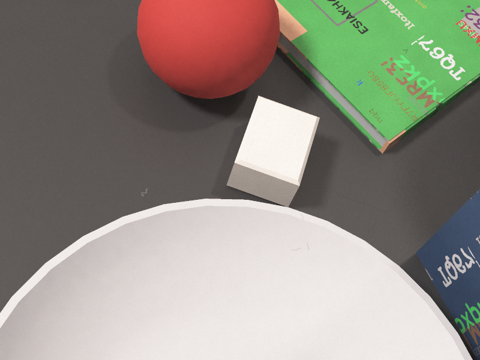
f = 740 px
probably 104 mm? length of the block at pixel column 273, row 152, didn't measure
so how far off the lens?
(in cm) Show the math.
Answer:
Physical span ~ 4.1 cm
Edges: (258, 196), (290, 107)
Span in pixels = sqrt((290 - 258)**2 + (196 - 107)**2) = 95 px
Distance = focal length * physical span / span in pixels = 740 * 4.1 / 95 = 31.9 cm
